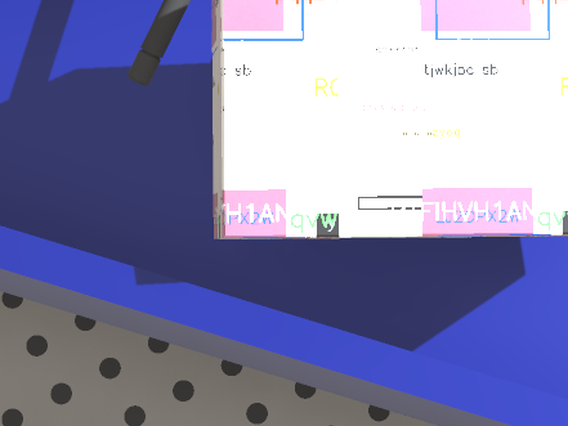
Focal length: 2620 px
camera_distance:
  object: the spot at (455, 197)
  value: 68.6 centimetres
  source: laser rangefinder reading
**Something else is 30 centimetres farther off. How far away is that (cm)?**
It works out to 98.6 centimetres.

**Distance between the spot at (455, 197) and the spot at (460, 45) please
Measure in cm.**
4 centimetres

